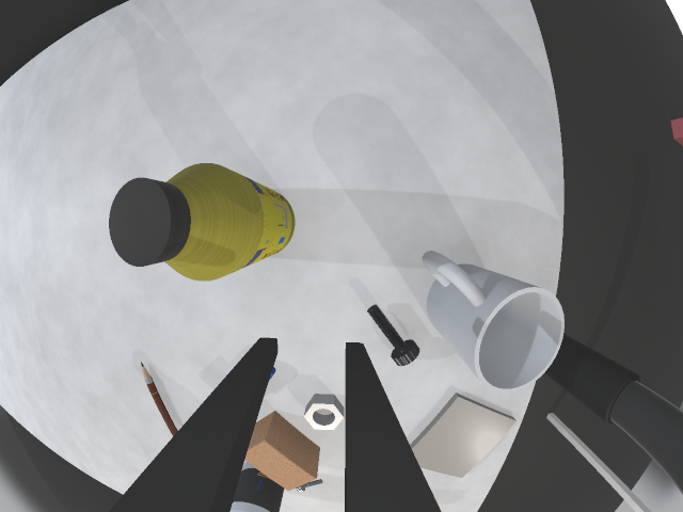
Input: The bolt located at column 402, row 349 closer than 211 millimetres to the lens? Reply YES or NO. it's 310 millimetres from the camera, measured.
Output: NO
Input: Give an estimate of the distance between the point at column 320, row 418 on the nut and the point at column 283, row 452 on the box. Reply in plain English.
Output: The segment joining the point at column 320, row 418 on the nut and the point at column 283, row 452 on the box has a length of 70 millimetres.
